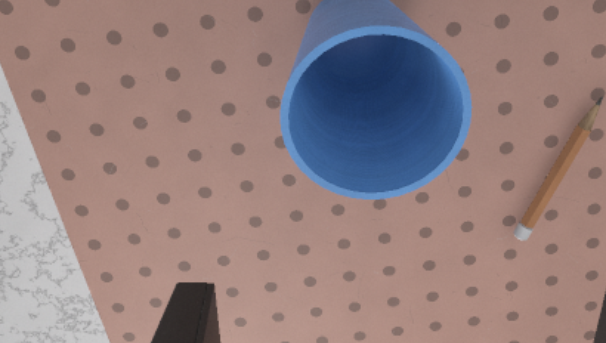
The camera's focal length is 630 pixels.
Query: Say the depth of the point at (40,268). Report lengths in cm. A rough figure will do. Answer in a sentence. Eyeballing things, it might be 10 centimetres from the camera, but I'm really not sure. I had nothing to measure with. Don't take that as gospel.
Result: Its depth is about 148 centimetres.
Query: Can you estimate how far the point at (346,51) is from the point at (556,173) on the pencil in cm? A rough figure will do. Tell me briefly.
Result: Somewhere around 13 centimetres.
